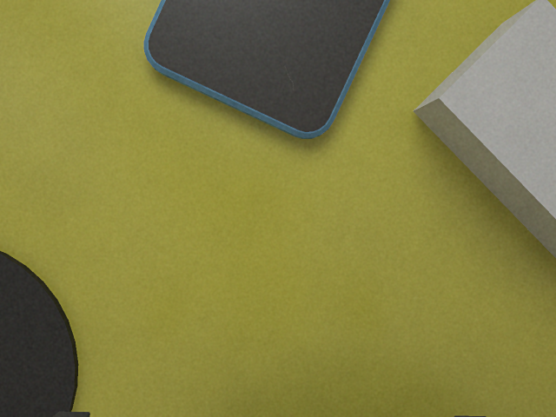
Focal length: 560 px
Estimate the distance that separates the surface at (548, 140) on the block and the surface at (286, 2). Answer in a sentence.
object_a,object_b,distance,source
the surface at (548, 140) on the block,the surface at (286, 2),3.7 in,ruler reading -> It comes to 3.7 in.
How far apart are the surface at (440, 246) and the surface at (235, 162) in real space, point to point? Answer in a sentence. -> I get 3.1 in.
